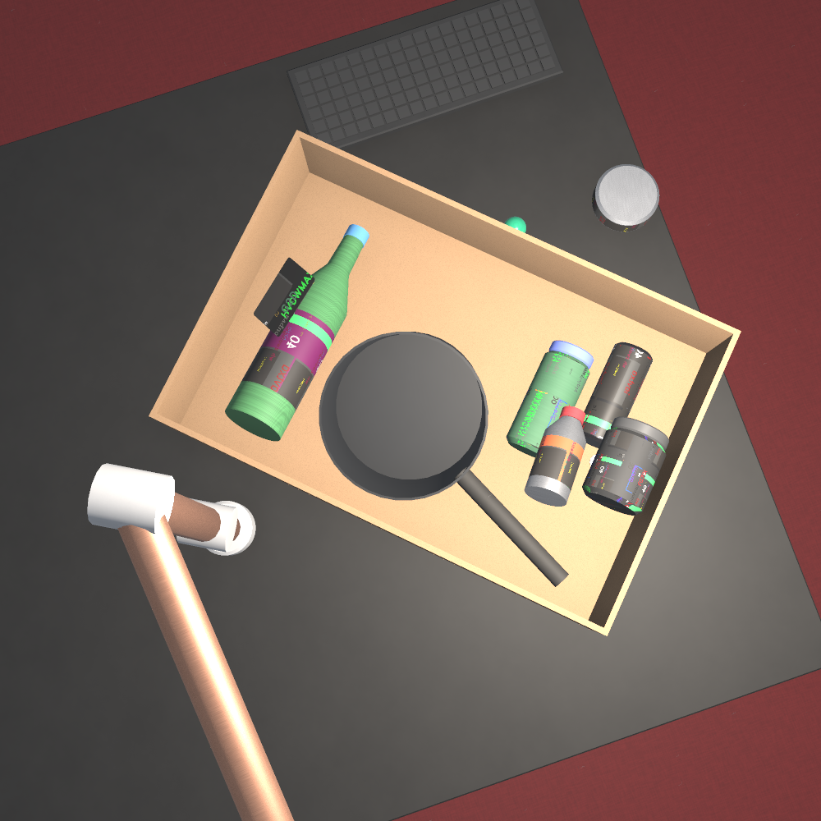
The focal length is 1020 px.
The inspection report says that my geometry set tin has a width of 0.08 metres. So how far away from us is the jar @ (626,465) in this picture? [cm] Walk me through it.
Actual span ≈ 7.5 cm
Edge pixels: (597, 452), (656, 478)
Span in the image = √((656 - 597)² + (478 - 452)²) = 64 px
Distance = focal length × actual span / span in the image = 1020 × 7.5 / 64 = 119.5 cm
